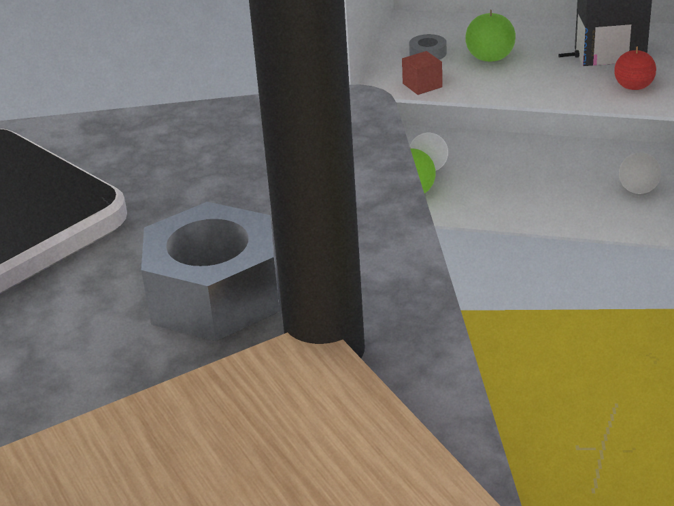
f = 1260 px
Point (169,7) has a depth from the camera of 2.769 m.
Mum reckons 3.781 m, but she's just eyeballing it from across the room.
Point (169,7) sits 2.769 m from the camera.
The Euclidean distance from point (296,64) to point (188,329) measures 0.087 m.
